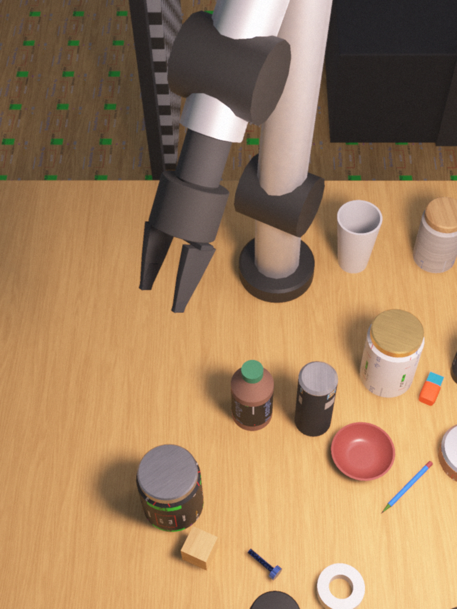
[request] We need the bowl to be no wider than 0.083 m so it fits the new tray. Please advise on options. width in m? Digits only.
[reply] 0.088
